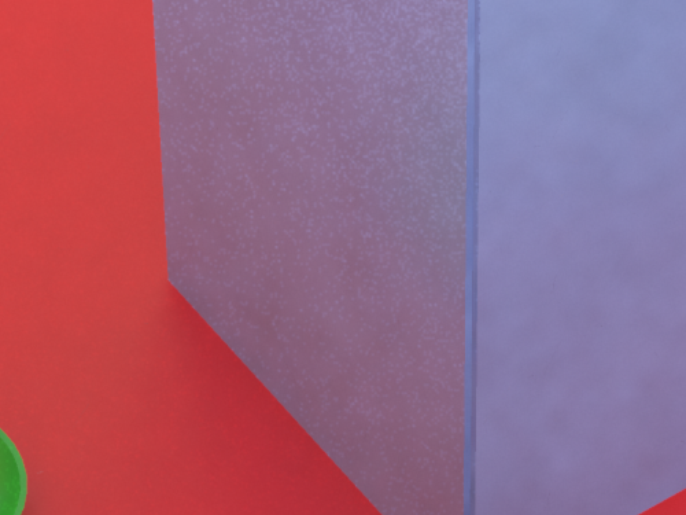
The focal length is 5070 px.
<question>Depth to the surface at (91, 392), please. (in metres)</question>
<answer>2.36 metres from the camera.</answer>
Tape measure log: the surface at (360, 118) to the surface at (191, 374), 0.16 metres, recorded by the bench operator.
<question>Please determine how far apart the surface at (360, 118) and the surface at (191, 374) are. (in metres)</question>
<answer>I get 0.16 metres.</answer>
